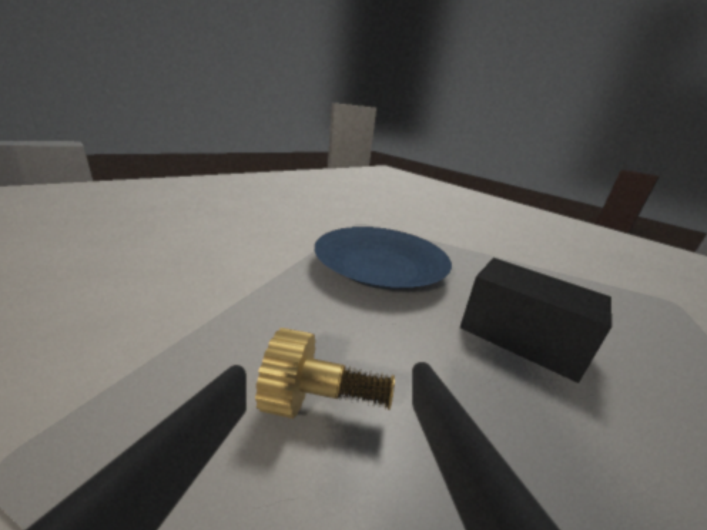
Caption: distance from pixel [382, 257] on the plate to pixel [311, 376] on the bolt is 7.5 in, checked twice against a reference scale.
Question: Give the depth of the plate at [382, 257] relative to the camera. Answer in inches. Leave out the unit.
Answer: 12.6

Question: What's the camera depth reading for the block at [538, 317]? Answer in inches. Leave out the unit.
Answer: 7.7

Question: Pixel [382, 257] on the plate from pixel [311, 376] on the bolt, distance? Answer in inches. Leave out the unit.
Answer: 7.5

